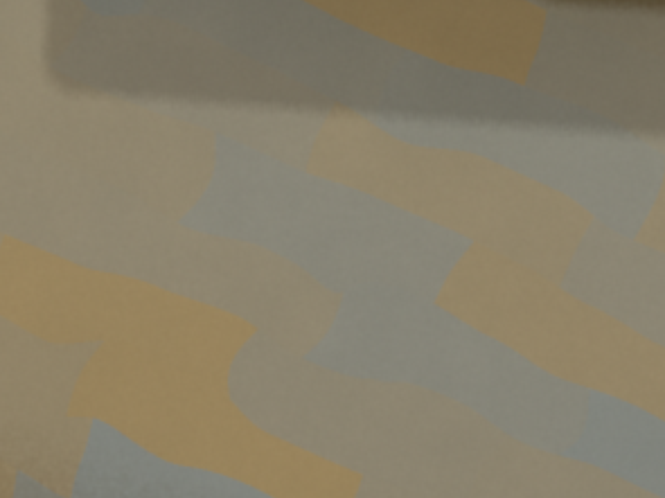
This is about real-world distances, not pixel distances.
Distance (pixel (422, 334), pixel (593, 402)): 21 mm.
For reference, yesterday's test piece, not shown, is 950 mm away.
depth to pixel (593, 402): 160 mm.
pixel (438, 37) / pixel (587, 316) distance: 36 mm.
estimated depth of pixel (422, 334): 159 mm.
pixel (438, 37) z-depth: 153 mm.
